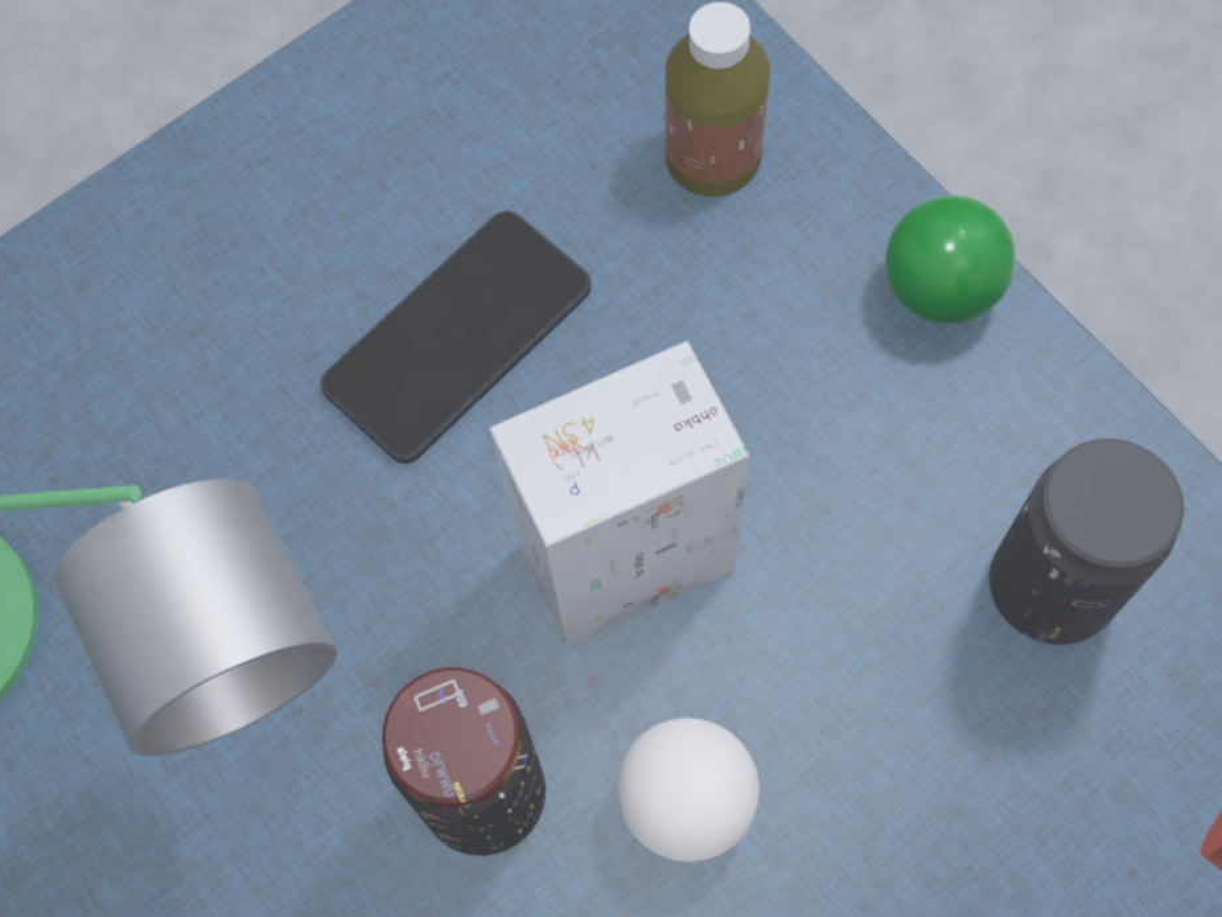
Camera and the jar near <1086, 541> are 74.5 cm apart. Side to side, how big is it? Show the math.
Depth ≈ 74.5 cm (from the question)
Endpoints: (1030, 492), (1138, 589)
Size in the image = √((1138 - 1030)² + (589 - 492)²) = 145 px
Focal length ≈ 1670 px
True size = depth × size in the image / focal length = 74.5 × 145 / 1670 = 6.5 cm
